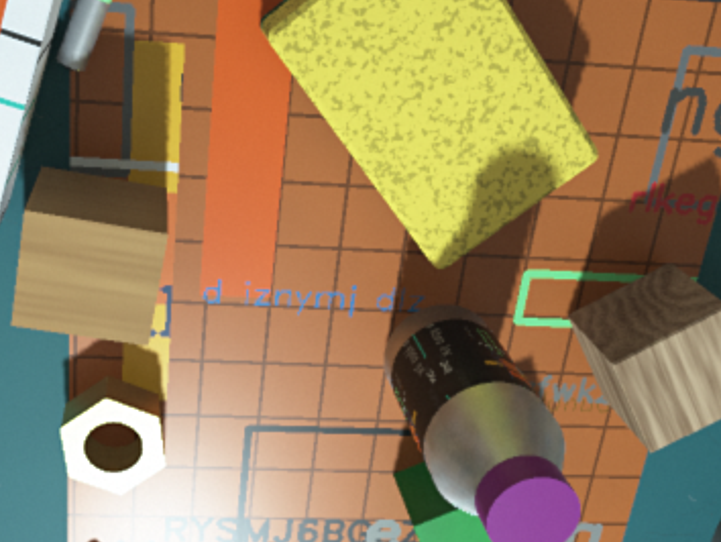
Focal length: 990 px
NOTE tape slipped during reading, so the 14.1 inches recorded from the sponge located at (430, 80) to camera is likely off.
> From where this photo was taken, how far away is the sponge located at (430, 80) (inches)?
13.3
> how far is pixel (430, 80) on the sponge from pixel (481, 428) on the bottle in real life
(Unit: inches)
4.6
